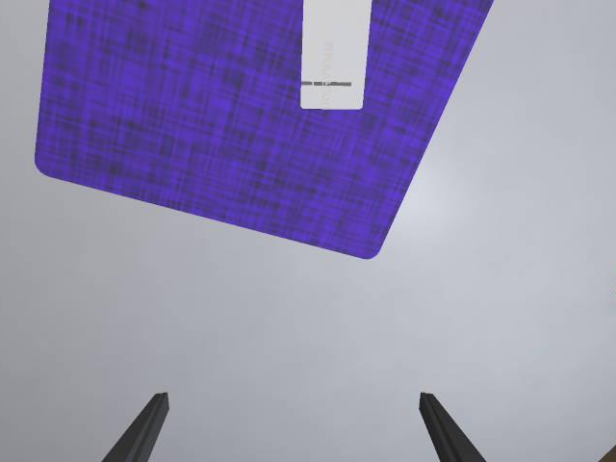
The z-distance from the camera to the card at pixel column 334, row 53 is 34 cm.
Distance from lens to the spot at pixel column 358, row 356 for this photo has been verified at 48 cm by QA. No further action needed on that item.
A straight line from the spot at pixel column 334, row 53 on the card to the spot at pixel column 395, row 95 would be 6.5 cm long.
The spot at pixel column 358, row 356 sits 48 cm from the camera.
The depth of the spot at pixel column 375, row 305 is 45.3 cm.
